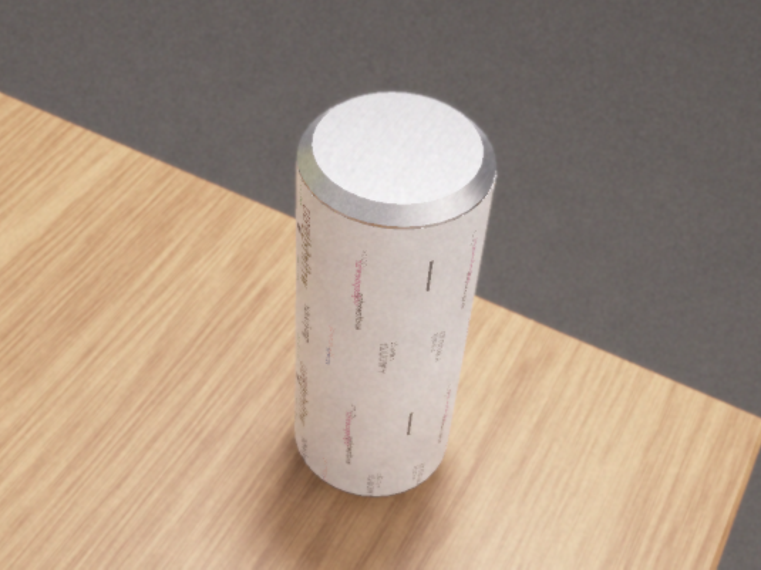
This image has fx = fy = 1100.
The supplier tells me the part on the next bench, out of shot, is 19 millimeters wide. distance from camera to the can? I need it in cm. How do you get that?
True span ~ 5.0 cm
Endpoints: (296, 279), (470, 310)
Span in the image = sqrt((470 - 296)**2 + (310 - 279)**2) = 177 px
Depth = focal length * true span / span in the image = 1100 * 5.0 / 177 = 31.1 cm
